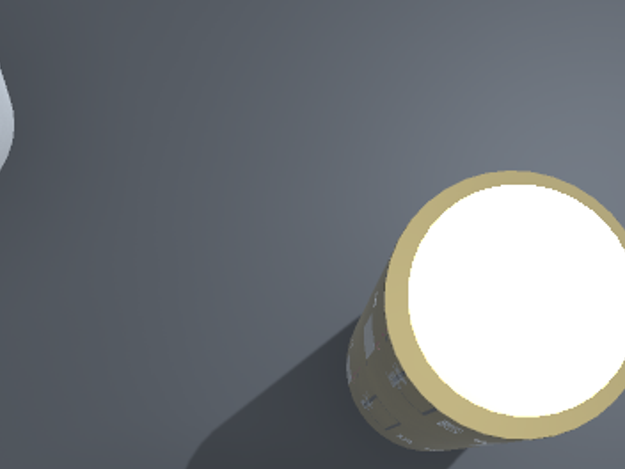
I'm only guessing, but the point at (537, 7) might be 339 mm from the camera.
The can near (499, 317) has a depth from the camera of 190 mm.
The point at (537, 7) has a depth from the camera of 351 mm.
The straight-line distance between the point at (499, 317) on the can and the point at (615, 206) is 162 mm.
